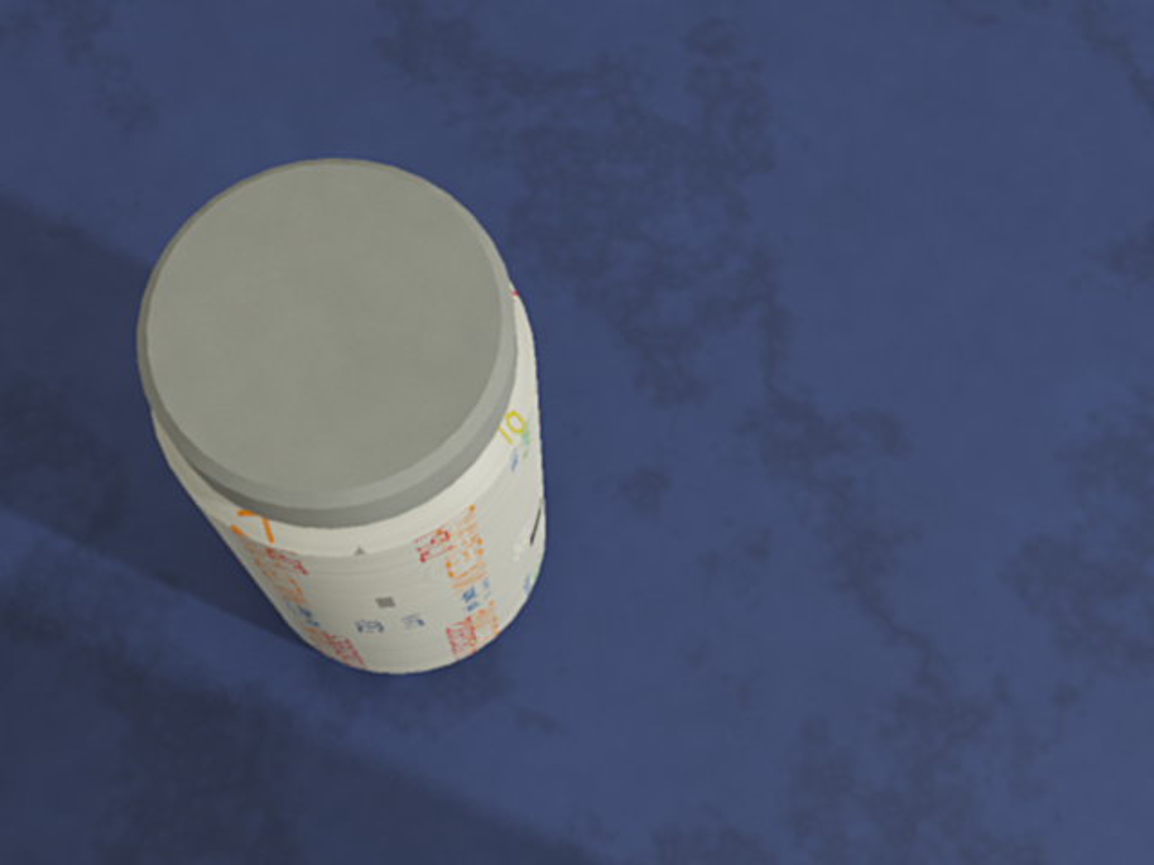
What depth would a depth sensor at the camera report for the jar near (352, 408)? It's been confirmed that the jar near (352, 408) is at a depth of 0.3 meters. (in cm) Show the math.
Distance = 30.0 cm (from the question)
Answer: 30.0 cm
